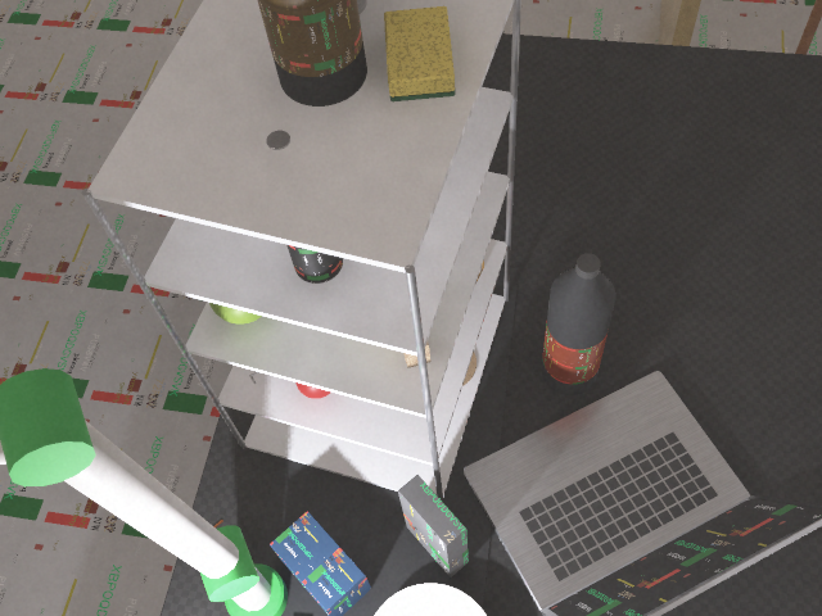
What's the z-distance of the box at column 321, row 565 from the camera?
about 1230 mm
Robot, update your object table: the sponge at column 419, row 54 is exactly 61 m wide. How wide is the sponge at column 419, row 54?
That 61 m doesn't fit this picture. I'd estimate 61 mm.
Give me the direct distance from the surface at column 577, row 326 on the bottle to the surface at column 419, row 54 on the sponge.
about 495 mm
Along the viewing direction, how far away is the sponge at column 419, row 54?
about 873 mm
